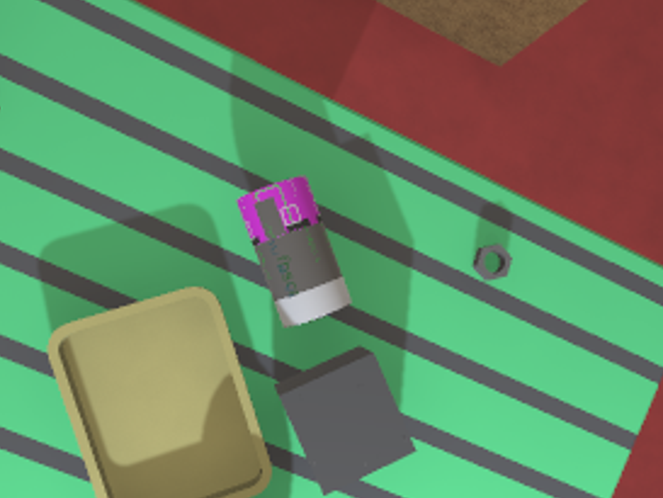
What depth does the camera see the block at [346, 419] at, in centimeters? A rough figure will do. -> about 36 cm
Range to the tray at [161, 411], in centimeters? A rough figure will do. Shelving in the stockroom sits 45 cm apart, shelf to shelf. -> about 38 cm
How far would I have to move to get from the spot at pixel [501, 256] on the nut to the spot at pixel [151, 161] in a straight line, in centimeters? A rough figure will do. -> about 17 cm
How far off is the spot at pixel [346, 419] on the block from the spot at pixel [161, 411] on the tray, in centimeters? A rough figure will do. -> about 9 cm
